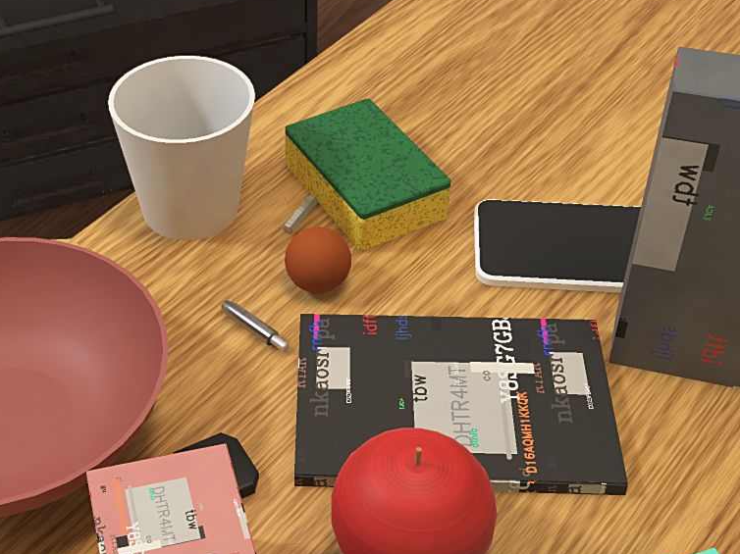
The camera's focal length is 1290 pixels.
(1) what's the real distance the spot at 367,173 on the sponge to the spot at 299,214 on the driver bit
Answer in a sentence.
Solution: A straight line from the spot at 367,173 on the sponge to the spot at 299,214 on the driver bit would be 5.1 cm long.
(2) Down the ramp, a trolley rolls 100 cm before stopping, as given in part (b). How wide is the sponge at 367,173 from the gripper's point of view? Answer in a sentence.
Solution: The width across the sponge at 367,173 works out to 7.3 cm.
